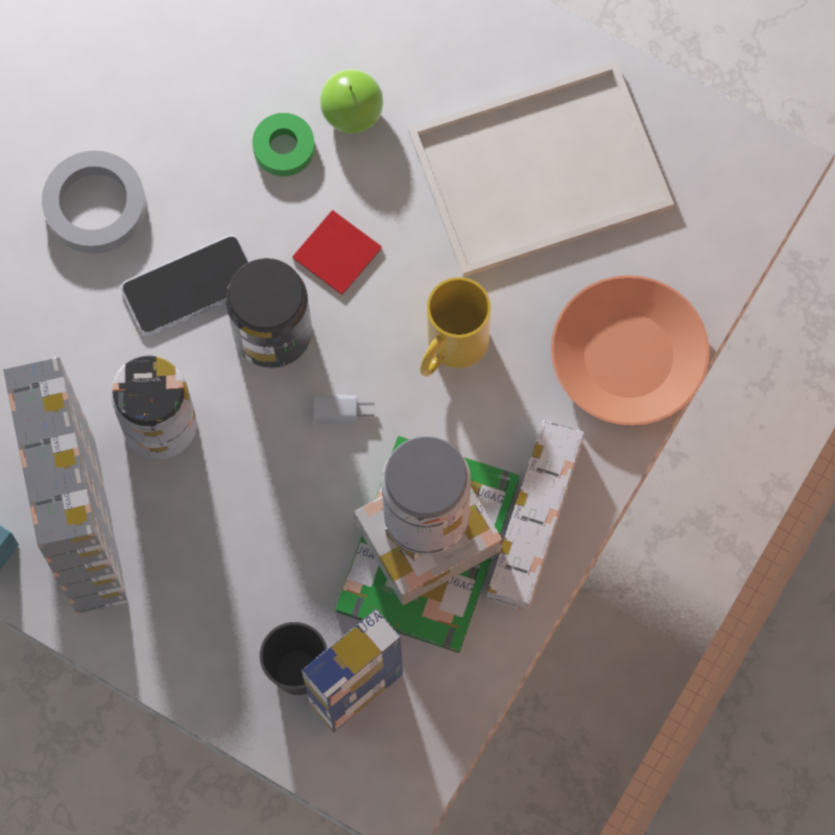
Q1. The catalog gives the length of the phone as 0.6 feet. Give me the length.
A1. The answer is 0.6 feet.

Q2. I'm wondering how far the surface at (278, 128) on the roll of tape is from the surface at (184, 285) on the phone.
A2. 0.9 feet

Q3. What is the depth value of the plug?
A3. Depth: 12.3 feet.

